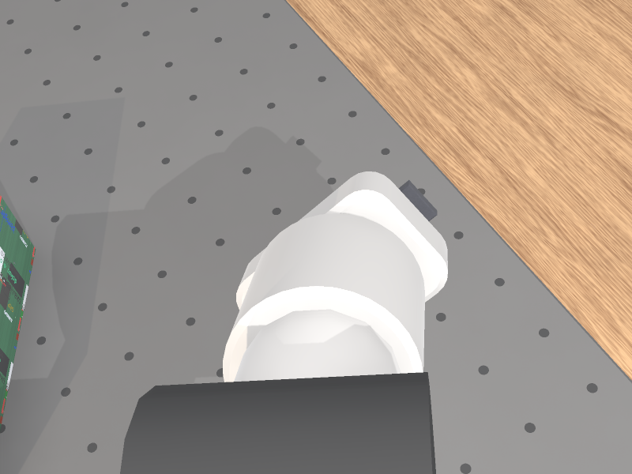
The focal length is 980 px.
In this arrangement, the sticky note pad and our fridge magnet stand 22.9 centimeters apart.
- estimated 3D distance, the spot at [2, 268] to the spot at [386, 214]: 28 centimeters
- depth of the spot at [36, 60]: 72.9 centimeters
